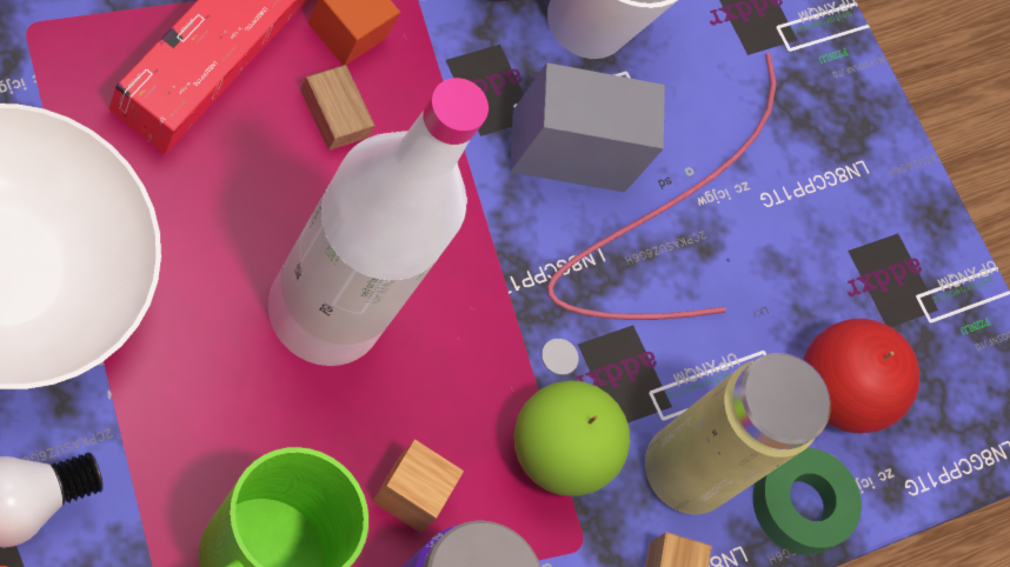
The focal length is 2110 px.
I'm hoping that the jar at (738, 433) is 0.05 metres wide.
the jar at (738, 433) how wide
0.06 metres
